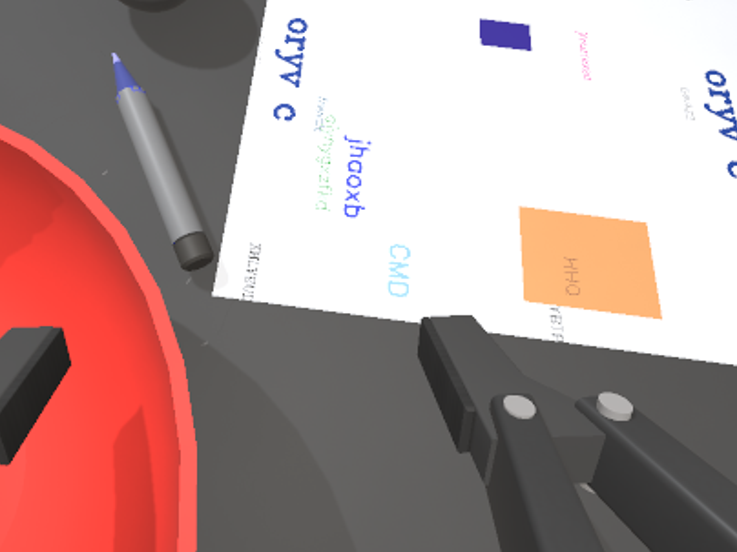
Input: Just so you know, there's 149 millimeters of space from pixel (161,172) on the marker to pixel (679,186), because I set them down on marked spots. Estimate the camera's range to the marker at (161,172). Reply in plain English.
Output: 113 millimeters from the camera.
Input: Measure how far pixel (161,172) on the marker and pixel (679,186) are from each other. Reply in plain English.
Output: Using the given value, 149 millimeters.
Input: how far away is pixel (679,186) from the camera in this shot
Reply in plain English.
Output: 154 millimeters.
